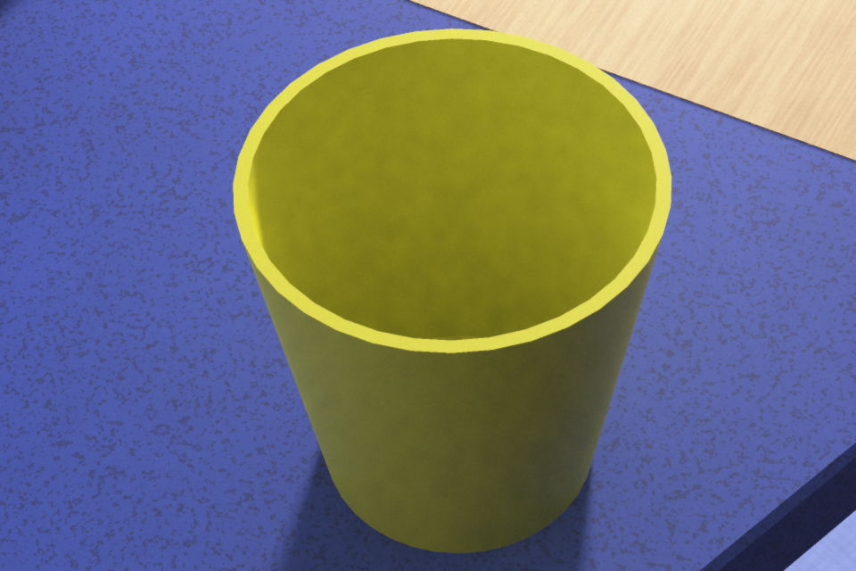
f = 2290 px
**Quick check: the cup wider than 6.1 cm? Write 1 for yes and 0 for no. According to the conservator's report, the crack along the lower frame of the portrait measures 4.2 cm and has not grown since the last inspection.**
1

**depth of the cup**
52.2 cm

